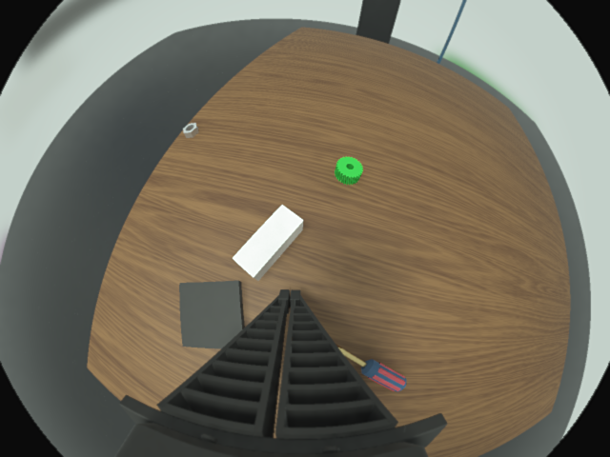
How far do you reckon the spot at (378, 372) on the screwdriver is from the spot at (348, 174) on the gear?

18.1 centimetres

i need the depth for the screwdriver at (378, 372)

12.8 centimetres

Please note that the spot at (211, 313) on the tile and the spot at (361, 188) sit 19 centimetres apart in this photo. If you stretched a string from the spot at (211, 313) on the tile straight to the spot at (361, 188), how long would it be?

19 centimetres

